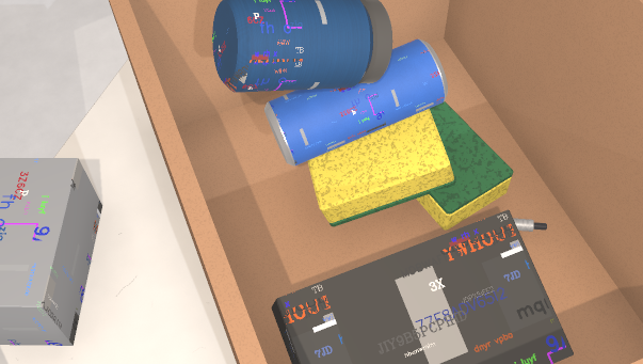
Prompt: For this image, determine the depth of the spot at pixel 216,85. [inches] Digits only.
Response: 25.8

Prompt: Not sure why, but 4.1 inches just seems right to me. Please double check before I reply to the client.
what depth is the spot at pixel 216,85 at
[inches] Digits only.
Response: 25.8

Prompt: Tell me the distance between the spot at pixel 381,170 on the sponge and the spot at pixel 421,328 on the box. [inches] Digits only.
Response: 5.7

